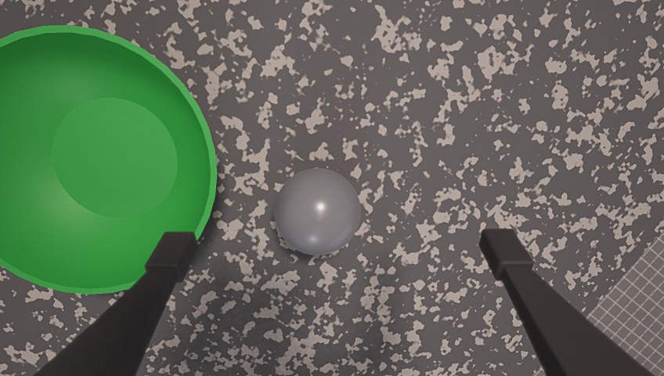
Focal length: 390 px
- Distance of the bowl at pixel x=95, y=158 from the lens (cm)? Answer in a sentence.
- The camera sees the bowl at pixel x=95, y=158 at a depth of 21.7 cm.
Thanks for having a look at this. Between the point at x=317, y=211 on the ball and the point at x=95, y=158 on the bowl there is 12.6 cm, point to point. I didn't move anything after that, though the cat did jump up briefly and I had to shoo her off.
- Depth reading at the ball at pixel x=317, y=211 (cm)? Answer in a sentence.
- The distance from the camera to the ball at pixel x=317, y=211 is 18.1 cm.
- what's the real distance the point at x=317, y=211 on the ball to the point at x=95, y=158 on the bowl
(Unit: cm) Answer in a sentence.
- The point at x=317, y=211 on the ball and the point at x=95, y=158 on the bowl are 12.6 cm apart.
